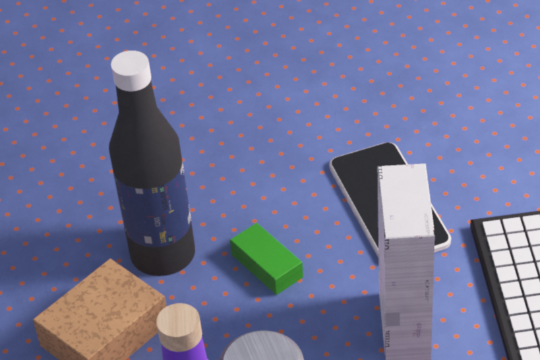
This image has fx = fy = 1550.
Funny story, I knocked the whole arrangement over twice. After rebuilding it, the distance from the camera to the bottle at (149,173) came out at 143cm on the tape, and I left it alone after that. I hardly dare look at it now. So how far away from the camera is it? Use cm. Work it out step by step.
Depth = 143.0 cm (your figure)
So the depth is 143.0 cm.
